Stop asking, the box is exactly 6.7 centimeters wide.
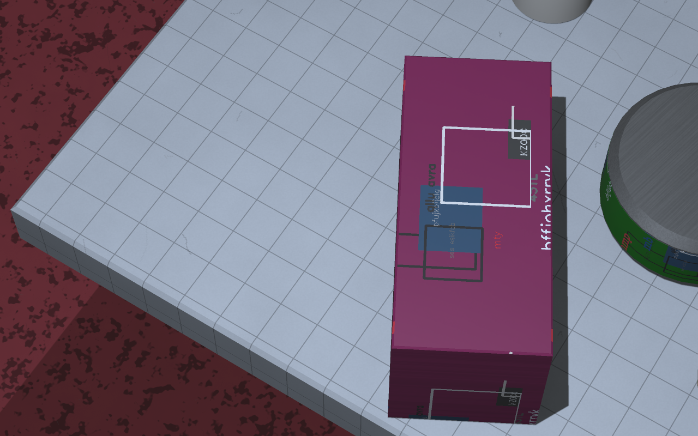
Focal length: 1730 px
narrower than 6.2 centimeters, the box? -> no
